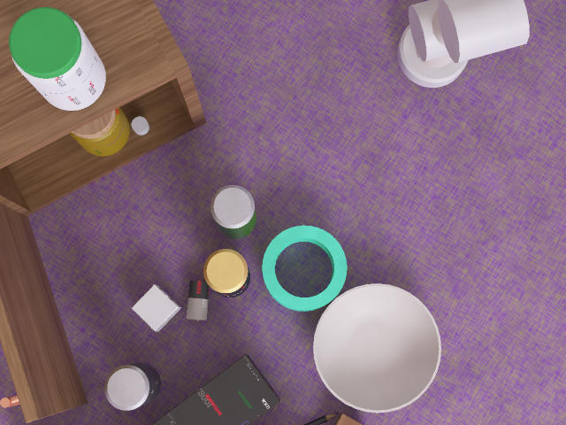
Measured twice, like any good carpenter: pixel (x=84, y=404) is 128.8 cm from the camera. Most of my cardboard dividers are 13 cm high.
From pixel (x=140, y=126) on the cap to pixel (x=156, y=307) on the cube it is 22.6 cm.
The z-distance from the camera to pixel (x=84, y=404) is 128.8 cm.
